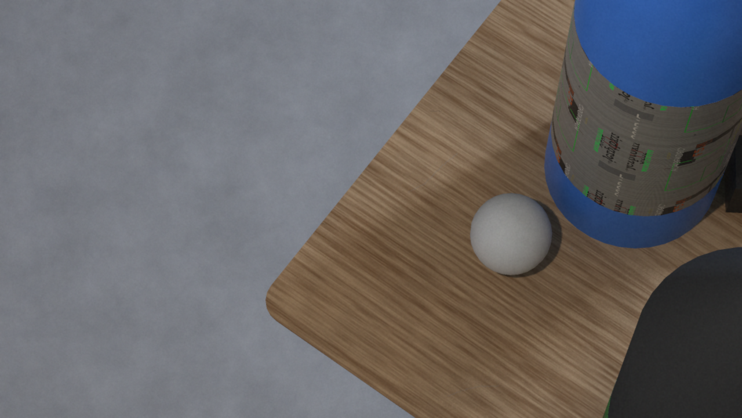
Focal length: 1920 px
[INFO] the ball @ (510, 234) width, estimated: 39 mm.
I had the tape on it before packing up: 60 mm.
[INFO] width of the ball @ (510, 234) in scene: 60 mm.
